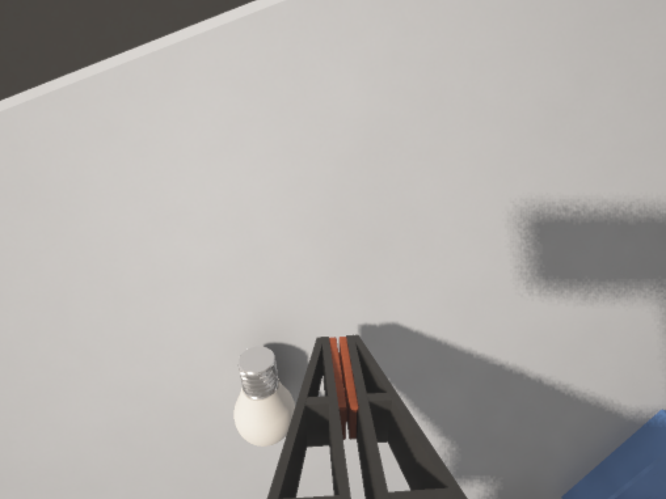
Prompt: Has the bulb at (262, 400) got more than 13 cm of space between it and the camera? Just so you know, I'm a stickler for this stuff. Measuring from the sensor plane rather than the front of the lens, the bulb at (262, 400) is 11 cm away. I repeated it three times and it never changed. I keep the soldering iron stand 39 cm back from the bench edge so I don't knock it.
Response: nope

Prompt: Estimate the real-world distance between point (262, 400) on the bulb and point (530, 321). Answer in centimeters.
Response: 7.7 cm

